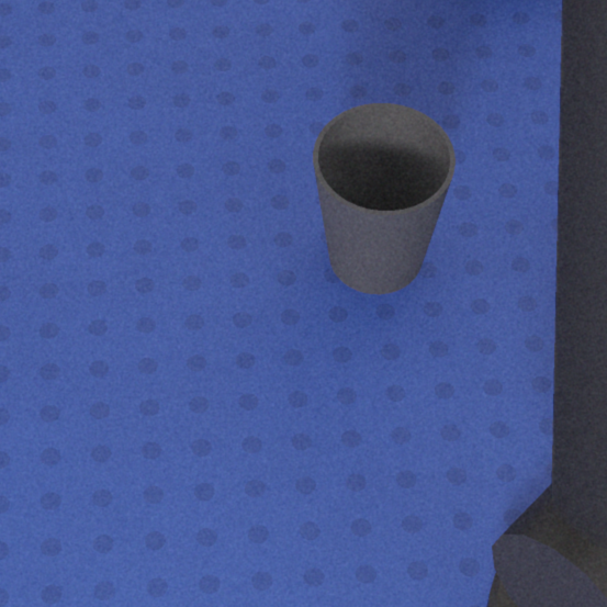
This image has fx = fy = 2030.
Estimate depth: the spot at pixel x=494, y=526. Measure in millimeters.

1103 mm

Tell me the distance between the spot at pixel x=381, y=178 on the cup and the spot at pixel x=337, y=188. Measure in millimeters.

29 mm

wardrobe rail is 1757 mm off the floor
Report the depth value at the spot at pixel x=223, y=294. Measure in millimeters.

1185 mm

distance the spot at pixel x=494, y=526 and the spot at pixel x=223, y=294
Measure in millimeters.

213 mm

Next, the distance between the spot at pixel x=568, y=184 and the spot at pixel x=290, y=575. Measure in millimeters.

387 mm

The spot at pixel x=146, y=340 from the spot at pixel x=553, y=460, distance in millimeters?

321 mm

